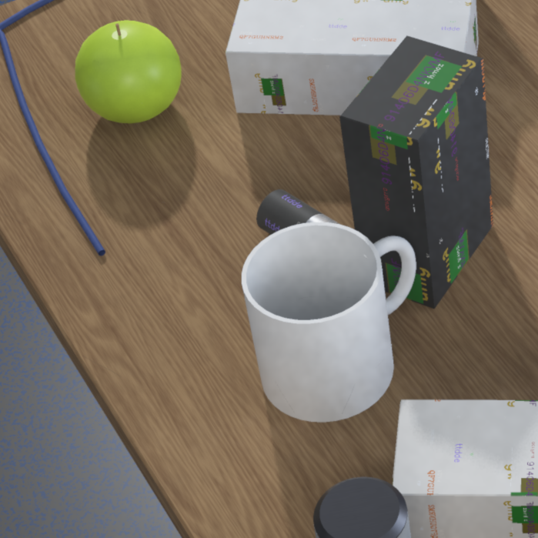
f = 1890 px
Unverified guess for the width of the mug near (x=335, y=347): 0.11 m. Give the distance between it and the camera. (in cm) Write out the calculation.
True size ≈ 10.1 cm
Edges: (246, 306), (389, 336)
Size in pixels = √((389 − 246)² + (336 − 306)²) = 146 px
Distance = focal length × true size / size in pixels = 1890 × 10.1 / 146 = 130.7 cm
